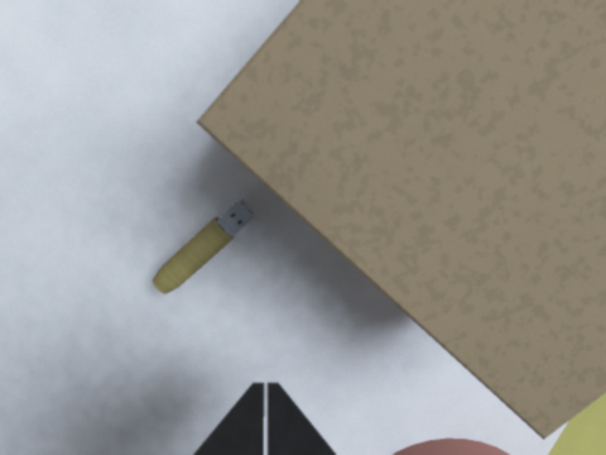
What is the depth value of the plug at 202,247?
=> 17.2 centimetres
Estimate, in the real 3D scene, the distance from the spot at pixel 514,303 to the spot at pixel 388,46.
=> 6.2 centimetres
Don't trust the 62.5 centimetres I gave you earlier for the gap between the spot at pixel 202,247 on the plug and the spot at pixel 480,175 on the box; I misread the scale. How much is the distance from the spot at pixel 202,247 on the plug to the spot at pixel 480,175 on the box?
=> 10.3 centimetres
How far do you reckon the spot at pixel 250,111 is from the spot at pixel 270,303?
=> 10.9 centimetres
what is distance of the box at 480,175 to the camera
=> 10.2 centimetres
